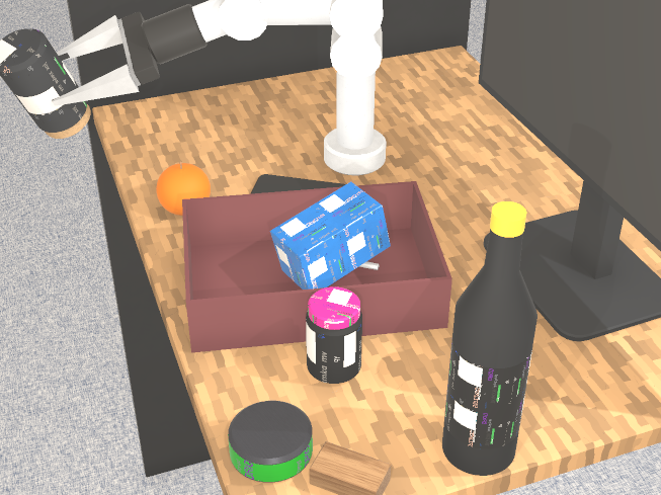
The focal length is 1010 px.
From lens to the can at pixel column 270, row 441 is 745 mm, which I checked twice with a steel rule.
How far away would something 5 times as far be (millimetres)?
3725 mm
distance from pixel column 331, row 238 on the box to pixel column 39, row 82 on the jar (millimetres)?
355 mm
